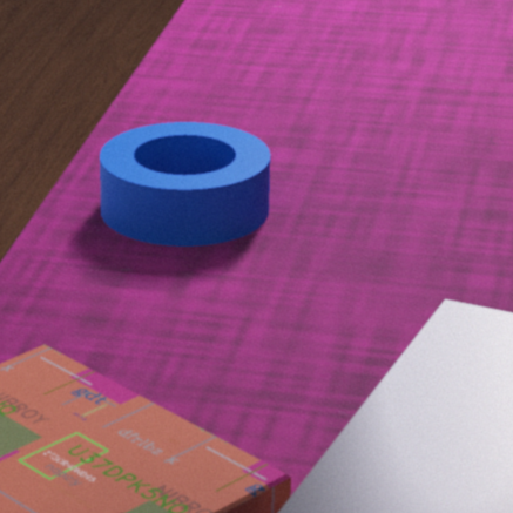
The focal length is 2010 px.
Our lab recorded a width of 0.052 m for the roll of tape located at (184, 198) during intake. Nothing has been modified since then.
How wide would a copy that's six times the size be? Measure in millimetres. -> It works out to 312 millimeters.
